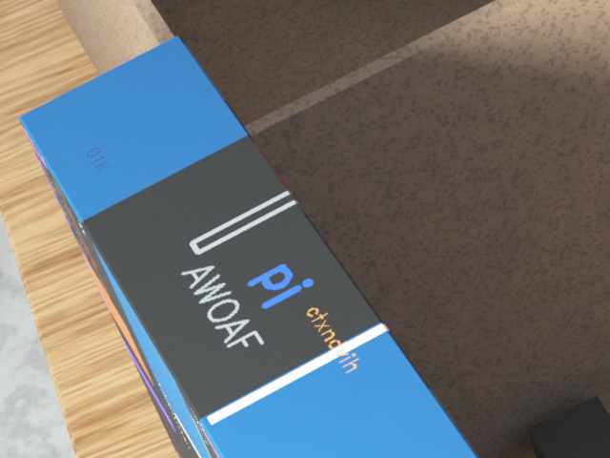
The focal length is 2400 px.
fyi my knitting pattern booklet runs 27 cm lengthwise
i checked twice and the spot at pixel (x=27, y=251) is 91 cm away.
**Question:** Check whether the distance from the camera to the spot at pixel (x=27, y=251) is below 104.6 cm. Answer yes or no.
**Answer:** Yes.

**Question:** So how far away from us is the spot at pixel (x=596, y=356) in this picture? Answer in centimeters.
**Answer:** About 77.1 cm.

